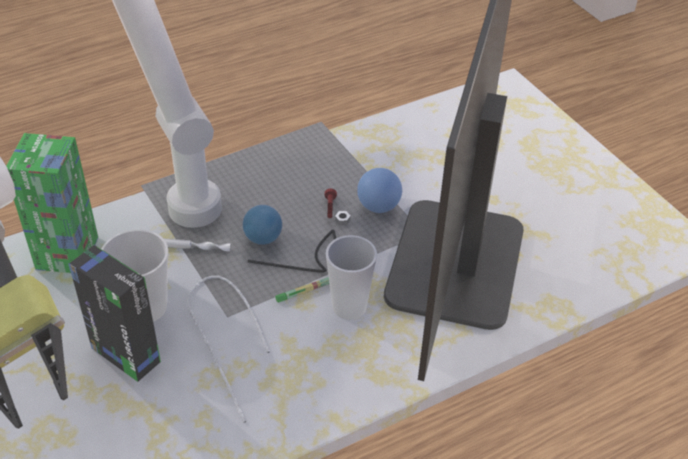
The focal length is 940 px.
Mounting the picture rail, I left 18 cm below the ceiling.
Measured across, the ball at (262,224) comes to 6 cm.
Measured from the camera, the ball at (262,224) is 132 cm away.
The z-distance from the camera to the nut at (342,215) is 139 cm.
